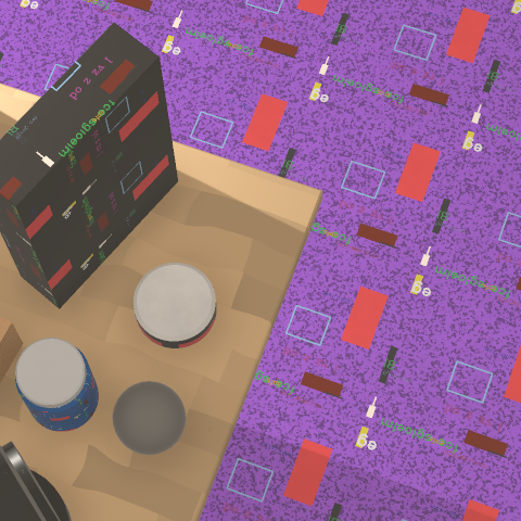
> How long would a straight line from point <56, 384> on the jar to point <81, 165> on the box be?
It's about 22 centimetres.
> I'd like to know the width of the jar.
7 centimetres
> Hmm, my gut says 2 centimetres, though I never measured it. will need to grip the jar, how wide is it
Probably around 7 centimetres.
